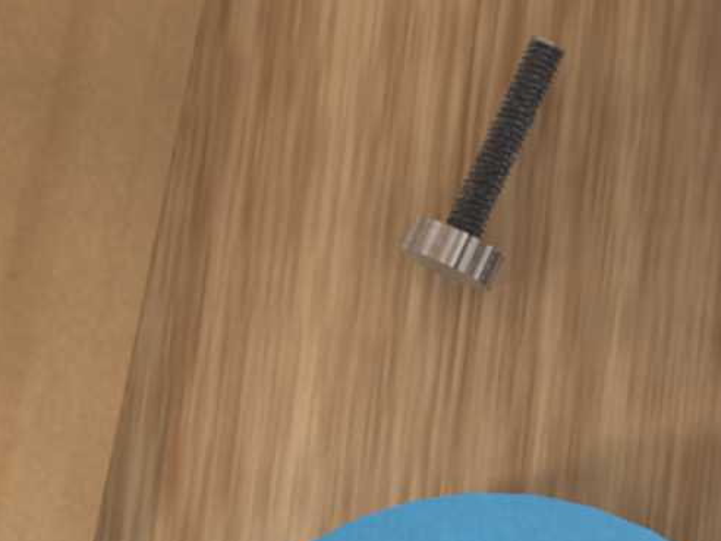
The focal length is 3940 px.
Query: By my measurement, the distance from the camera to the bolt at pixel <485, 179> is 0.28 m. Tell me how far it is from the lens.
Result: That's 0.28 m.
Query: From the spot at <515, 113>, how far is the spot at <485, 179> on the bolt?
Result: Straight line: 0.005 m.
